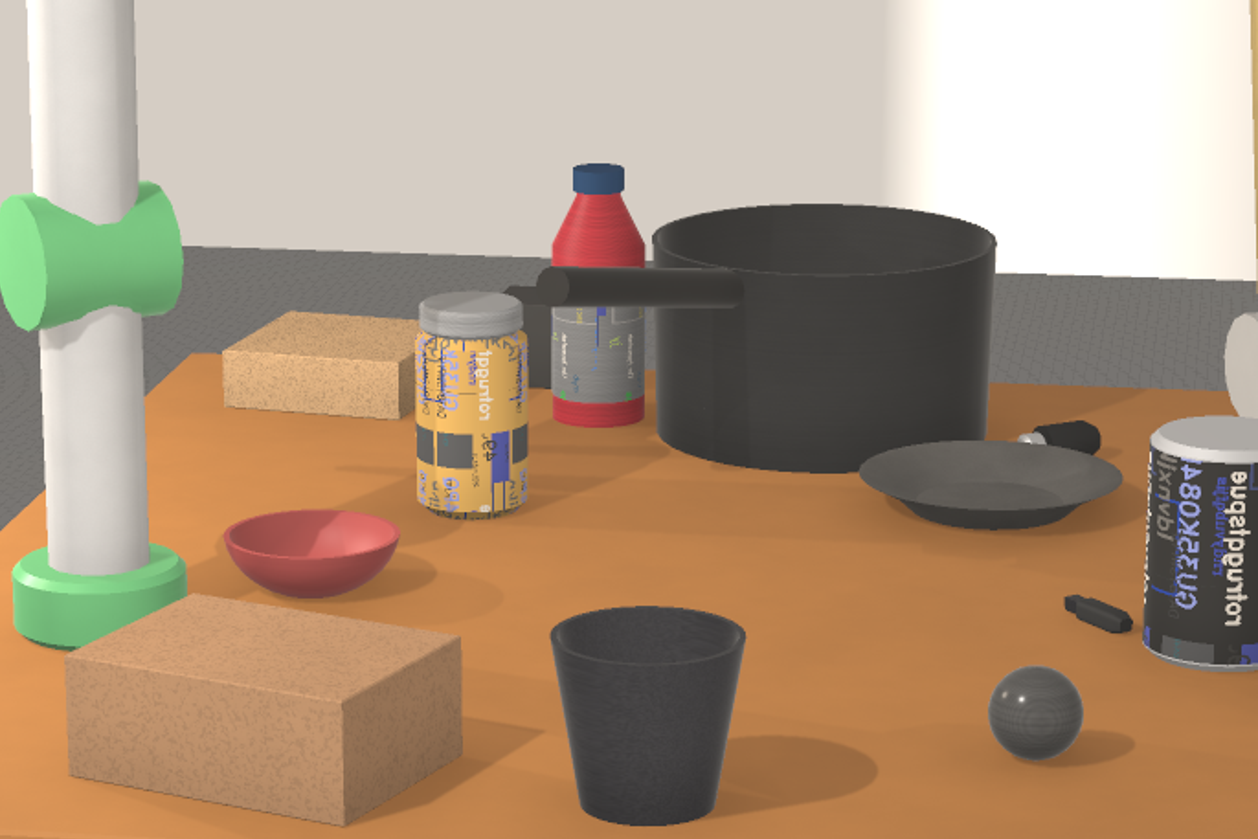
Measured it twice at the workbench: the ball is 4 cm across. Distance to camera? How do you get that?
Real span ≈ 4.0 cm (given)
Opposite edges: (988, 712), (1082, 712)
Apparent span = 1082 − 988 = 94 px
Focal length ≈ 4050 px
Distance from the camera = focal length × real span / apparent span = 4050 × 4.0 / 94 = 172.3 cm
